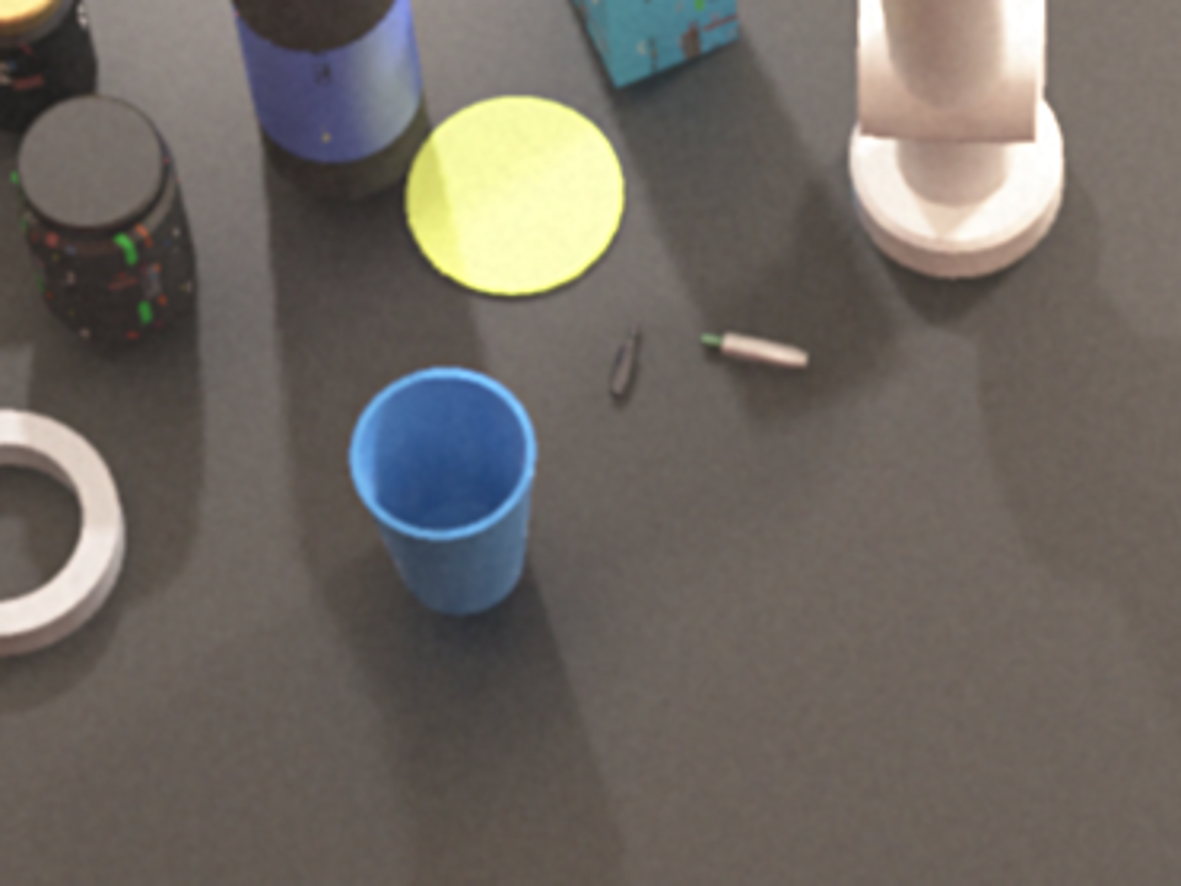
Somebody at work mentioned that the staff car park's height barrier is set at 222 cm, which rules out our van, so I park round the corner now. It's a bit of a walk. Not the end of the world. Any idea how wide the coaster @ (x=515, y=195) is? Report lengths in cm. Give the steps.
Depth ≈ 373.2 cm
Edge pixels: (407, 196), (620, 196)
Size in pixels = 620 - 407 = 213 px
Focal length ≈ 8350 px
Physical size = depth × size in pixels / focal length = 373.2 × 213 / 8350 = 9.5 cm
